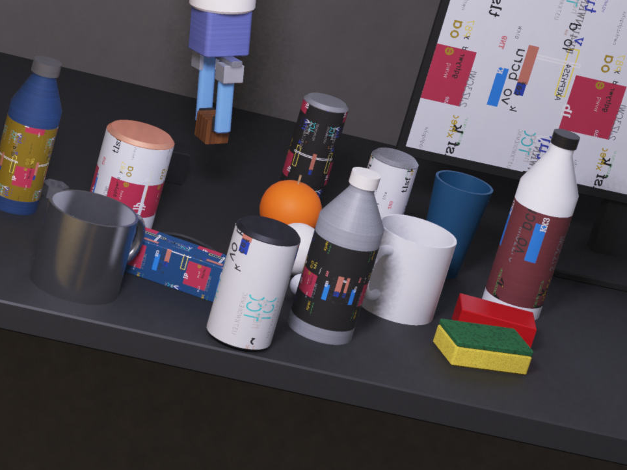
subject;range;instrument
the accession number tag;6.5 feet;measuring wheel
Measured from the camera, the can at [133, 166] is 9.1 feet away.
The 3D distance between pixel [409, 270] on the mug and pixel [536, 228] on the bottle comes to 0.6 feet.
